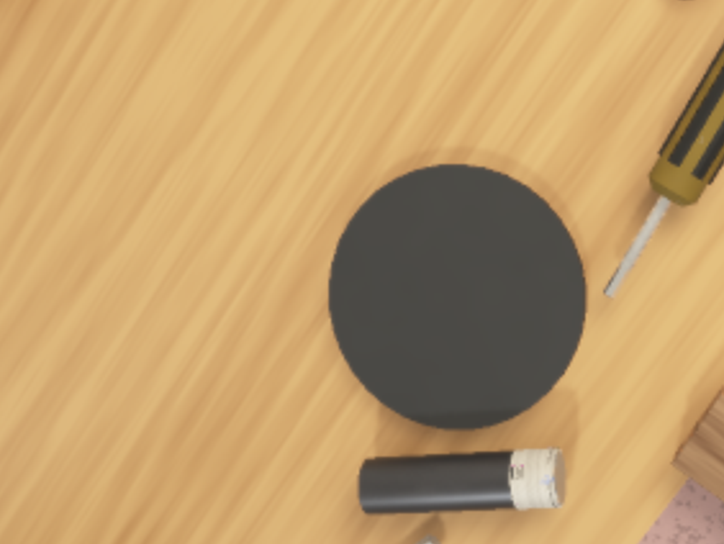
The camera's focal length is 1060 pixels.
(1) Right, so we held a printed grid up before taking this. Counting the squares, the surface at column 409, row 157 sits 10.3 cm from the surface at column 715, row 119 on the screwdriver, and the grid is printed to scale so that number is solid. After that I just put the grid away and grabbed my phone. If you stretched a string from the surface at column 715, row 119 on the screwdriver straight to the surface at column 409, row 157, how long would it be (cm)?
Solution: 10.3
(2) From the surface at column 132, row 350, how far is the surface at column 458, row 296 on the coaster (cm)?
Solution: 12.4
